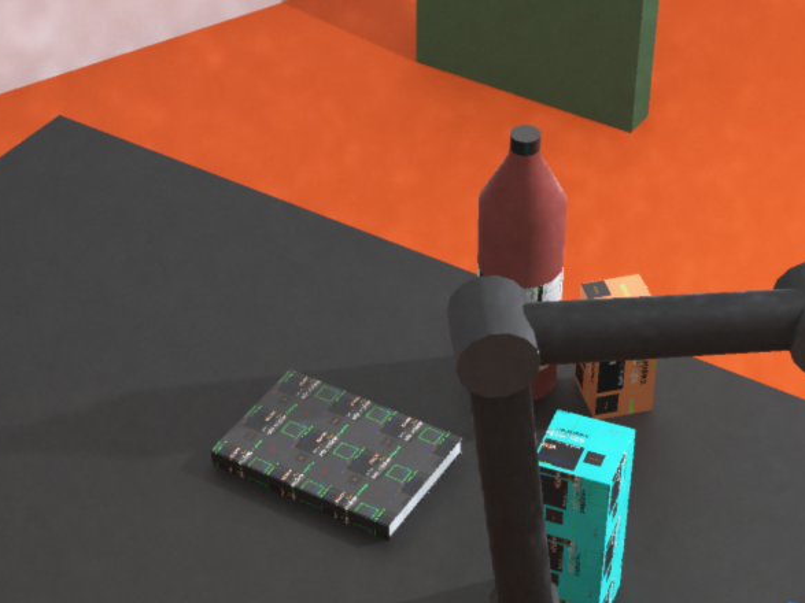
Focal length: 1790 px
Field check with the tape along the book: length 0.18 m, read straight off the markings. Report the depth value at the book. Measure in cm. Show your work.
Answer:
Actual span = 18.0 cm (given)
Endpoints: (247, 412), (430, 491)
Span in pixels = √((430 − 247)² + (491 − 412)²) = 199 px
Depth = focal length × actual span ÷ span in pixels = 1790 × 18.0 ÷ 199 = 161.9 cm
